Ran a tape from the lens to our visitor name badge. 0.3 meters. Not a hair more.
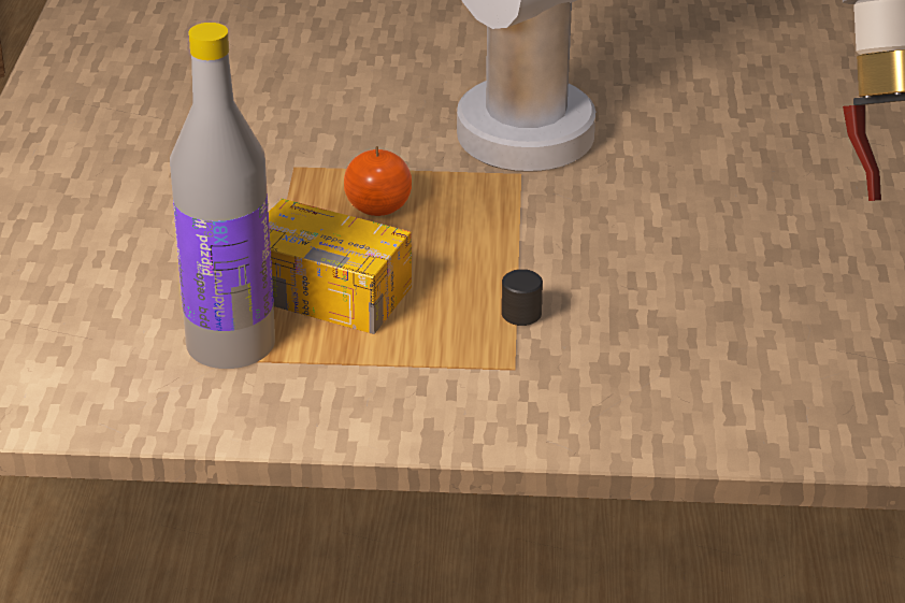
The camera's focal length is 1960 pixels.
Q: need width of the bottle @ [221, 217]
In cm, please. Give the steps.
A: Depth ≈ 156.8 cm
Edges: (173, 198), (267, 192)
Apparent size = √((267 - 173)² + (198 - 192)²) = 94 px
True size = depth × apparent size / focal length = 156.8 × 94 / 1960 = 7.5 cm
